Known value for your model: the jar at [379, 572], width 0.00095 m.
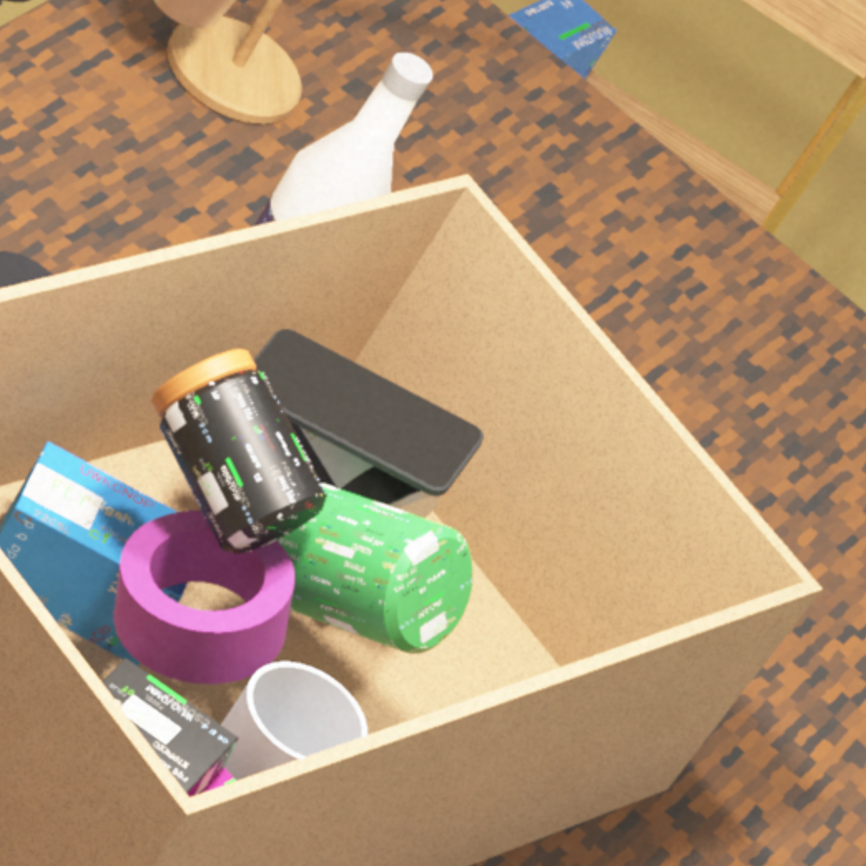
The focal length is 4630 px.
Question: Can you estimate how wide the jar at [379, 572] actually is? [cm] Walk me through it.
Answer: 0.00095 m can't be right, so I'll go by the picture.
Distance from the camera: about 302.5 cm
Edge pixels: (350, 632), (396, 509)
Apparent span = sqrt((396 - 350)^2 + (632 - 509)^2) = 131 px
True span = distance from the camera * apparent span / focal length = 302.5 * 131 / 4630 = 8.6 cm
